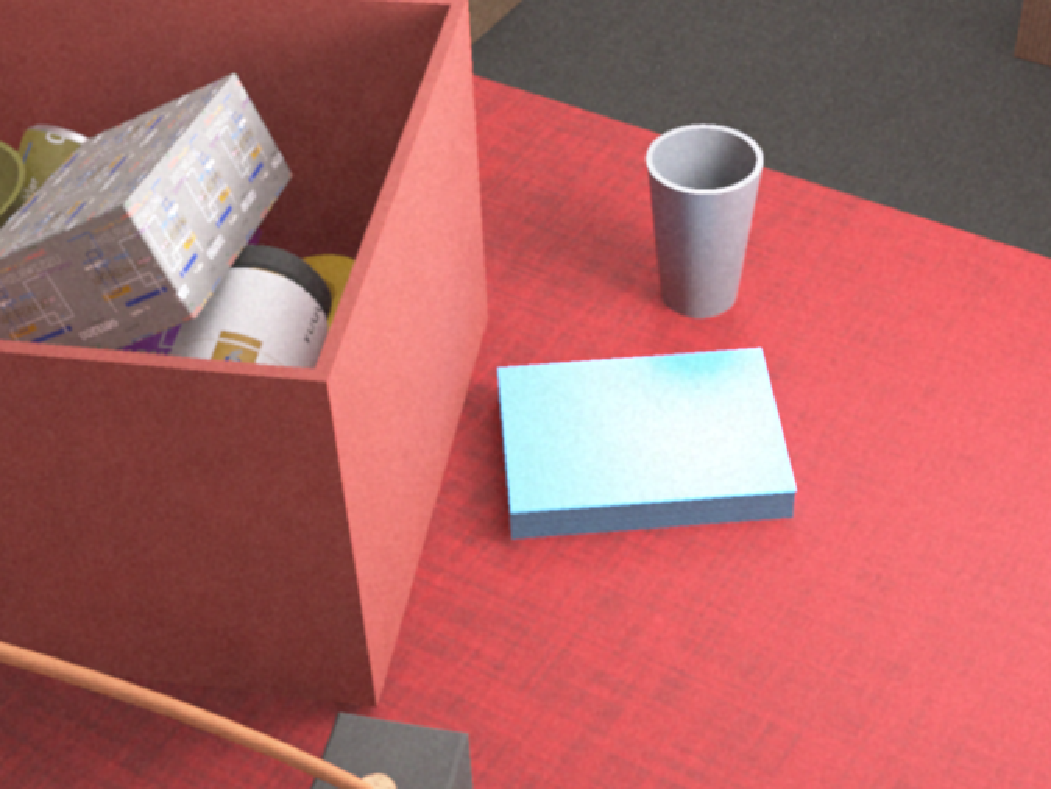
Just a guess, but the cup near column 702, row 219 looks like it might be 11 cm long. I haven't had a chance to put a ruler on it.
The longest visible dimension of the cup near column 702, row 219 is 11.4 cm.
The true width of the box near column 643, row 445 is 15.2 cm.
